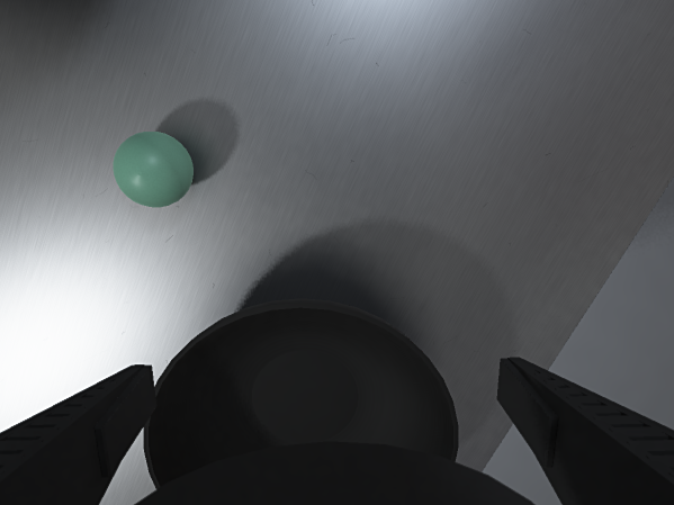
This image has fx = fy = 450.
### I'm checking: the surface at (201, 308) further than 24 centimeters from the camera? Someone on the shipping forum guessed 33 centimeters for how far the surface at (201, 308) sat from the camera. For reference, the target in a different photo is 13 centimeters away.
Yes

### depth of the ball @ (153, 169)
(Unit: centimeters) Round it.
I'd estimate 23 centimeters.

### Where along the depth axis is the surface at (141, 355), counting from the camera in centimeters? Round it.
Approximately 31 centimeters.

